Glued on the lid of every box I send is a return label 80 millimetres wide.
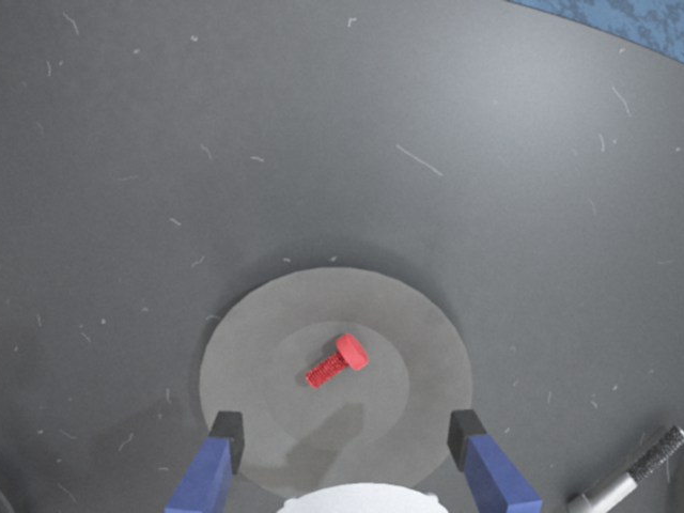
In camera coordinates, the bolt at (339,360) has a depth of 236 millimetres.
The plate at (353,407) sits 256 millimetres from the camera.
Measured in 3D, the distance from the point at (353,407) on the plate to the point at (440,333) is 67 millimetres.
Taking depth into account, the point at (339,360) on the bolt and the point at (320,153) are 106 millimetres apart.
